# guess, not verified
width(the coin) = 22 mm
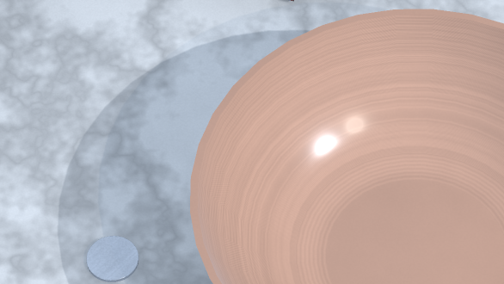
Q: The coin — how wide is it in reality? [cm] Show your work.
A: Distance from the camera ≈ 98.4 cm
Opposite edges: (86, 259), (138, 259)
Apparent size = 138 − 86 = 52 px
Focal length ≈ 2390 px
Physical size = distance from the camera × apparent size / focal length = 98.4 × 52 / 2390 = 2.1 cm
